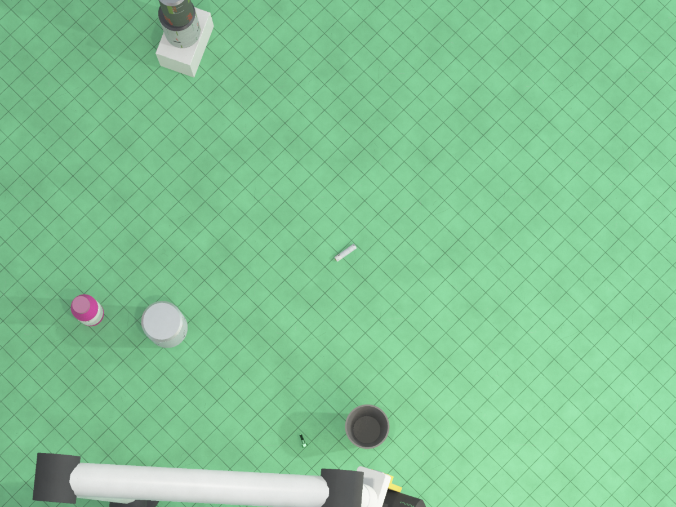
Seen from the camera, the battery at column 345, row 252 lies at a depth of 3.4 meters.
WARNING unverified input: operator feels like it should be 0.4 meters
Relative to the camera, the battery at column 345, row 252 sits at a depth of 3.4 meters.
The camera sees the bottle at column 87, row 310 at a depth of 3.2 meters.
